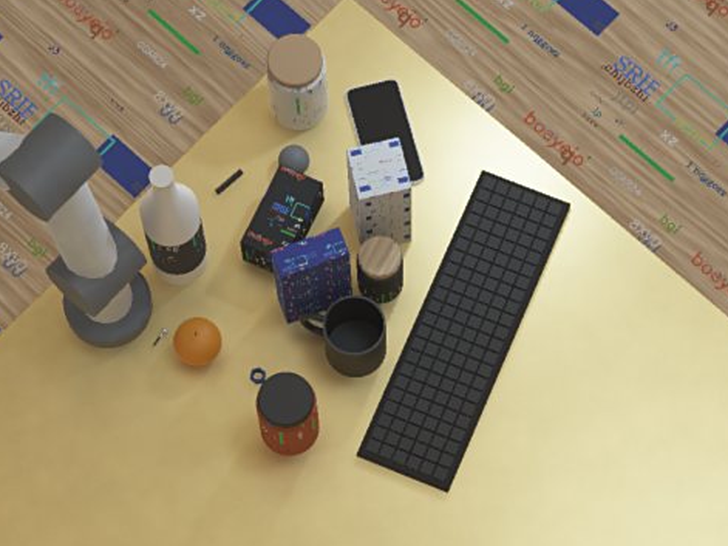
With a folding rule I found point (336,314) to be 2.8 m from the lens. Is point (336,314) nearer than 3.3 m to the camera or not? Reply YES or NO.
YES

